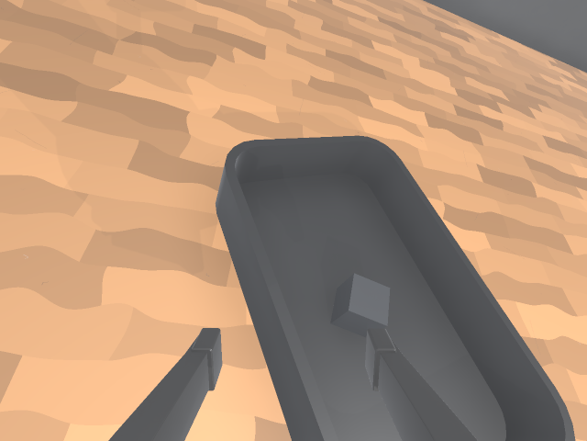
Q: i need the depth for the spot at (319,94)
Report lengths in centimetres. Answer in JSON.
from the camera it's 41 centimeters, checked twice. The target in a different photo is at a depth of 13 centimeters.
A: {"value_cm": 41}
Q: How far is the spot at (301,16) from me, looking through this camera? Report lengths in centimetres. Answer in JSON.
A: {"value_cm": 51.3}
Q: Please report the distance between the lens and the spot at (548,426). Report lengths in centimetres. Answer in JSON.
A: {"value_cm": 21.5}
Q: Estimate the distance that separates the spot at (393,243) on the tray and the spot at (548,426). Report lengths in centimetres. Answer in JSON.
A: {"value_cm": 16.3}
